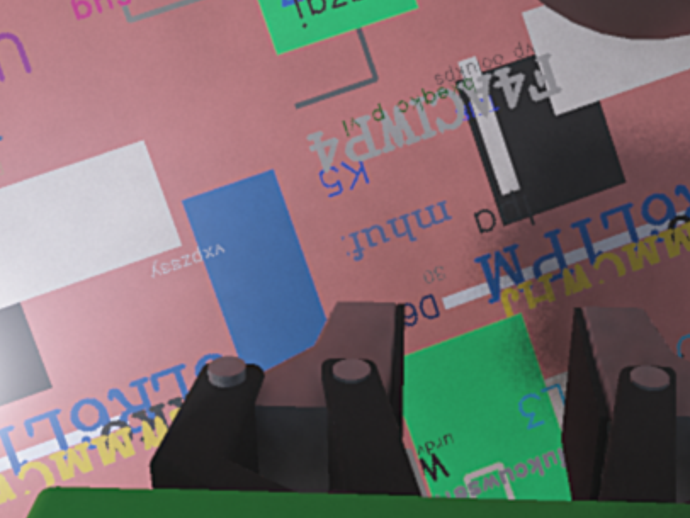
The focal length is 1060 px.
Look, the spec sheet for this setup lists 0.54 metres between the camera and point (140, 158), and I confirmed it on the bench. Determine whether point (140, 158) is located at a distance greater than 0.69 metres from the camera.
no
